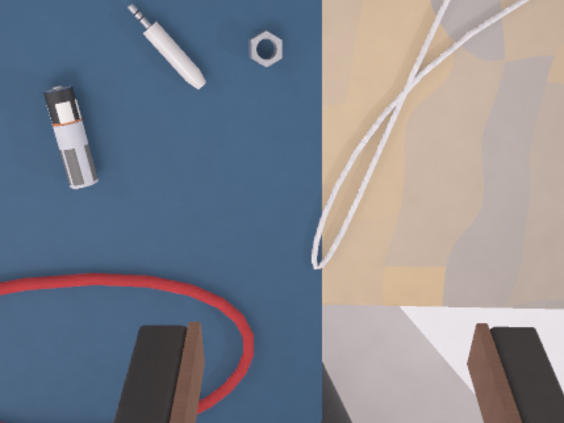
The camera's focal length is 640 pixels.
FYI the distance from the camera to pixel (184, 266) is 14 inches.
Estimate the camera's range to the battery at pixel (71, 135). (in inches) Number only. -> 12.3
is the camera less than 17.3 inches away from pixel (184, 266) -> yes
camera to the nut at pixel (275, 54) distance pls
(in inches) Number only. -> 12.8
